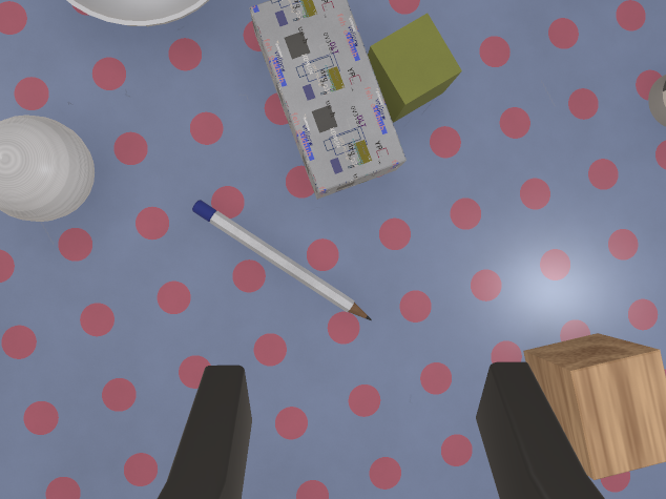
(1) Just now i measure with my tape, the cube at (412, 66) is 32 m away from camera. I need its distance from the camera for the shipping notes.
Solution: 32 m can't be right. It looks like about 32 cm.
